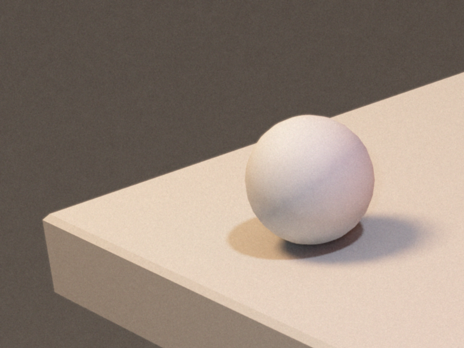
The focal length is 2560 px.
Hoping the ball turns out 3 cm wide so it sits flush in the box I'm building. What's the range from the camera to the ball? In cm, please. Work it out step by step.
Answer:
True size: about 3.9 cm
Edge pixels: (249, 204), (369, 156)
Size in pixels = sqrt((369 - 249)^2 + (204 - 156)^2) = 129 px
Depth = focal length * true size / size in pixels = 2560 * 3.9 / 129 = 77.4 cm
